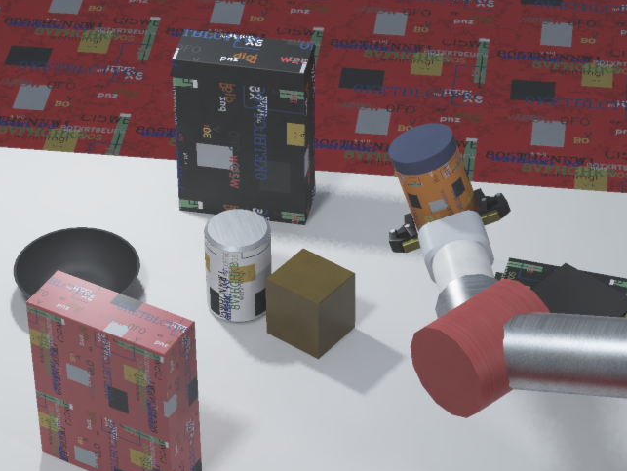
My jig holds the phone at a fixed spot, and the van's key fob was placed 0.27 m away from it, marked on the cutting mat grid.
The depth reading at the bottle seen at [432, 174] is 2.33 m.
